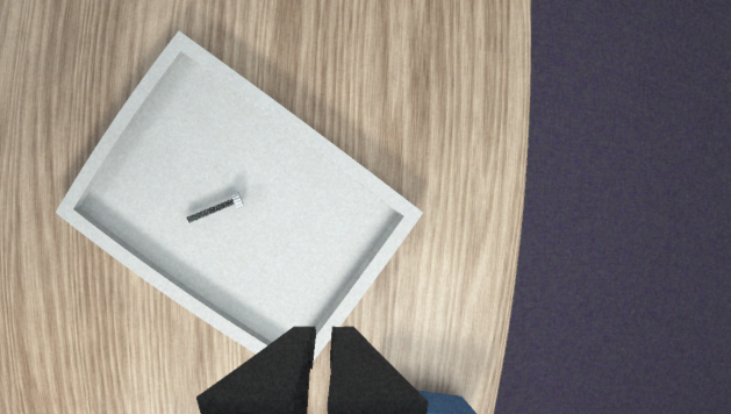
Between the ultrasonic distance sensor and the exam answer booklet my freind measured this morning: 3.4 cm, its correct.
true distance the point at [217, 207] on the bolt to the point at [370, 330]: 11.6 cm
